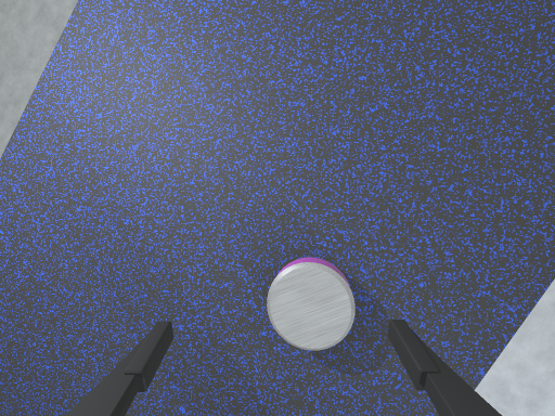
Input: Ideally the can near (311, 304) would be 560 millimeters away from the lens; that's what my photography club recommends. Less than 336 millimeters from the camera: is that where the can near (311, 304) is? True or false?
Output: True.
